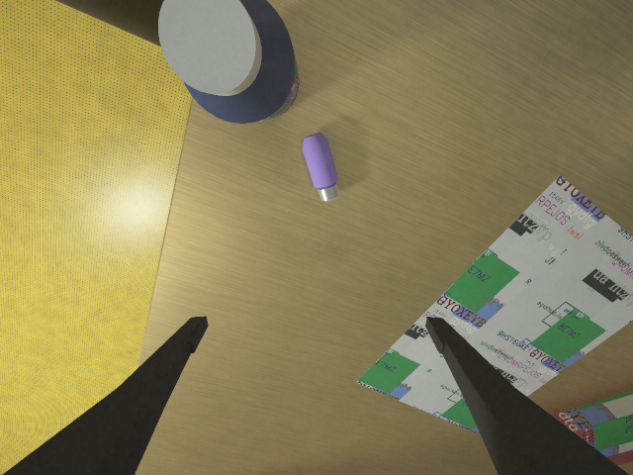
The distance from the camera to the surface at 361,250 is 0.257 metres.
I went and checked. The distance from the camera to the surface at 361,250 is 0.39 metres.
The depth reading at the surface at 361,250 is 0.39 metres.
